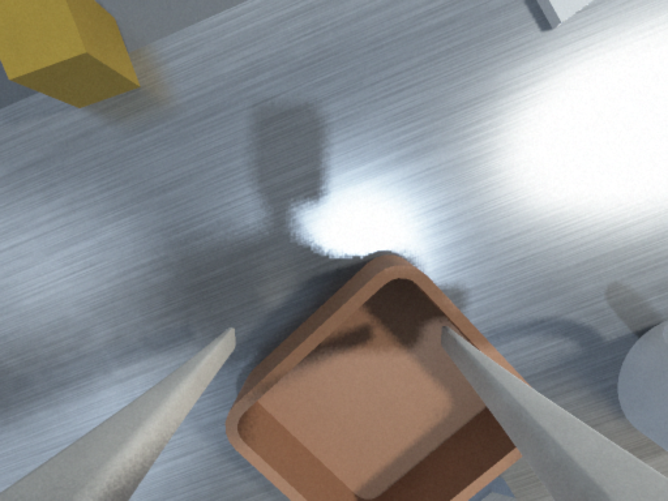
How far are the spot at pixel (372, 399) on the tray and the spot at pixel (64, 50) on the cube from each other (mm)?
226 mm.
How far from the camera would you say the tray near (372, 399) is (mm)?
181 mm.
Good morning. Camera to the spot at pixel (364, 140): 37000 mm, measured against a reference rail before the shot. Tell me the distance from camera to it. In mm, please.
Roughly 165 mm. The 37000 mm figure must have the wrong number or unit.
